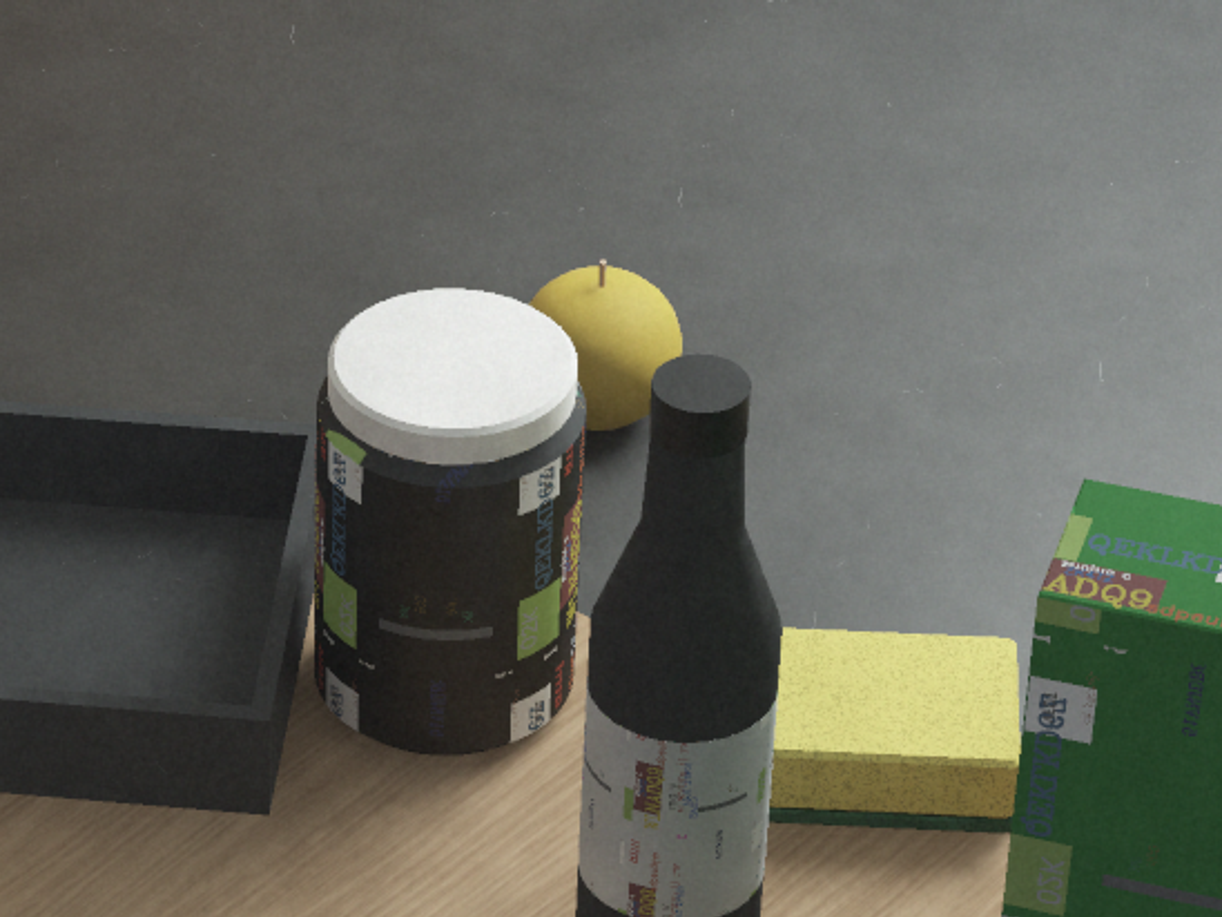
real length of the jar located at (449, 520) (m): 0.16
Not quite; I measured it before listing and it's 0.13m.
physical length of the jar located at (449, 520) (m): 0.13
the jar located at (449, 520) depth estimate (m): 1.6
